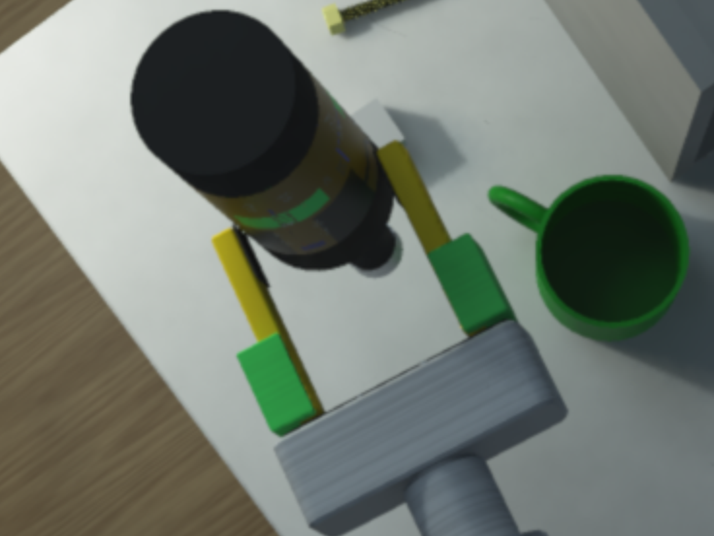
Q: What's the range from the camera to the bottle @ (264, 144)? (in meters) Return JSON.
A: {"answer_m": 1.31}
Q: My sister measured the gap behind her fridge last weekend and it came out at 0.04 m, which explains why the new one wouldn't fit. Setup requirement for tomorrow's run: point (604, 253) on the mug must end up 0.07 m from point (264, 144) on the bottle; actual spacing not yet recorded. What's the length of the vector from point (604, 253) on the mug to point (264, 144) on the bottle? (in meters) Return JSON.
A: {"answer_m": 0.47}
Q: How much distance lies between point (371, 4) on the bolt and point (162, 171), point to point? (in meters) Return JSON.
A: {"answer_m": 0.16}
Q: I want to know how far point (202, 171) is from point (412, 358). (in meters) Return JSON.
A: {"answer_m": 0.45}
